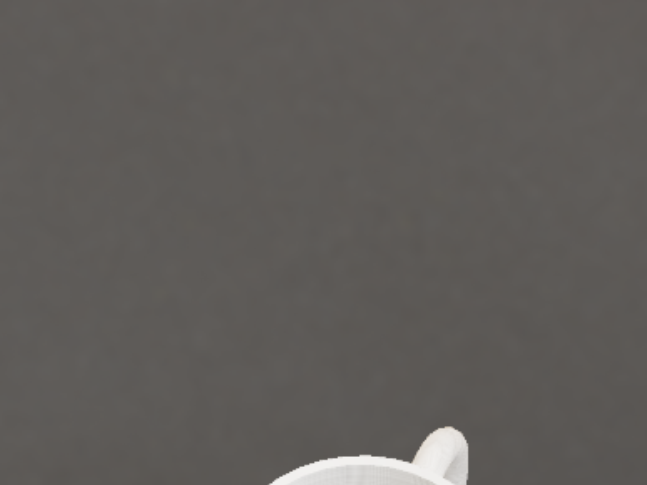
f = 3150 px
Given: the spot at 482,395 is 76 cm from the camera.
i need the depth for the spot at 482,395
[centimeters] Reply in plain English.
The stated value is 76 cm.
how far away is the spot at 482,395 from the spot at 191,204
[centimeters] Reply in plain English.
I get 9.3 cm.
